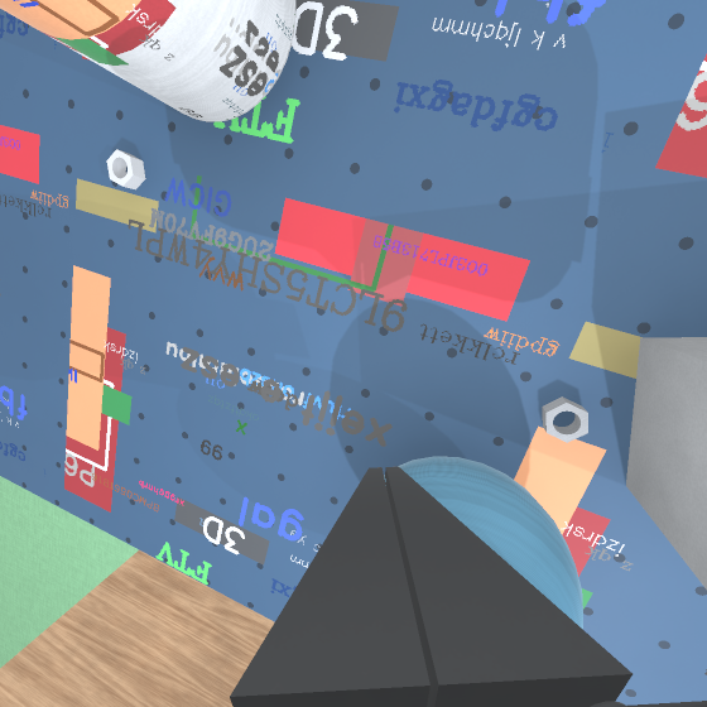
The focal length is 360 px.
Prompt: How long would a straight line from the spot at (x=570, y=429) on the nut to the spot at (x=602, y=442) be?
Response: 13 mm

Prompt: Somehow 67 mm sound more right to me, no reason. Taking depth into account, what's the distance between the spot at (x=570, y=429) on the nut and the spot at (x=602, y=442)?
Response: 13 mm

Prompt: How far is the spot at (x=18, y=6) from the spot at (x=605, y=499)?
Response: 219 mm

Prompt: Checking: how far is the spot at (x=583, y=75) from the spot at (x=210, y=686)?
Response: 647 mm

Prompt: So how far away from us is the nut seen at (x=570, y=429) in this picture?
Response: 129 mm

